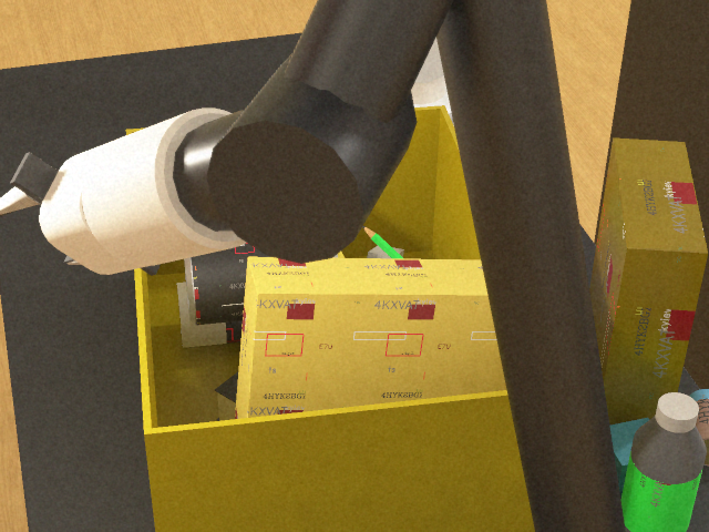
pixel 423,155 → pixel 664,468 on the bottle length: 16.7 inches
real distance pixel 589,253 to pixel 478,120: 31.9 inches
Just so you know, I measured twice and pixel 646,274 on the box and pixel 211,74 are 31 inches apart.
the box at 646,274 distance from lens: 40.2 inches
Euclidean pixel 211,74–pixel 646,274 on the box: 31 inches
